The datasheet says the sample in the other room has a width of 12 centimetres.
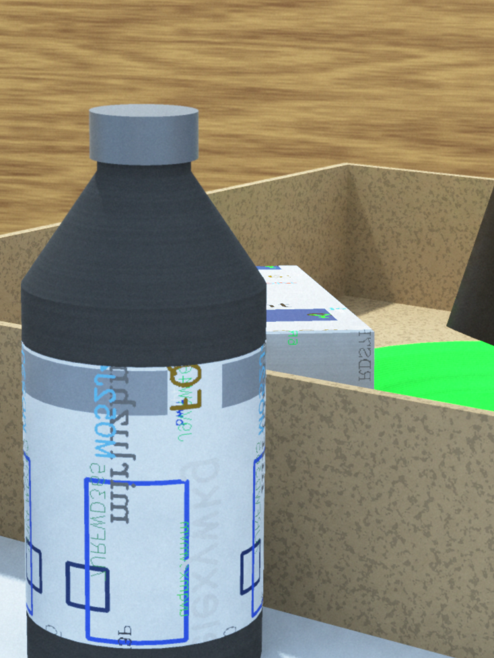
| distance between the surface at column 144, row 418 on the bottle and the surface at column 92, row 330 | 2.7 centimetres. |
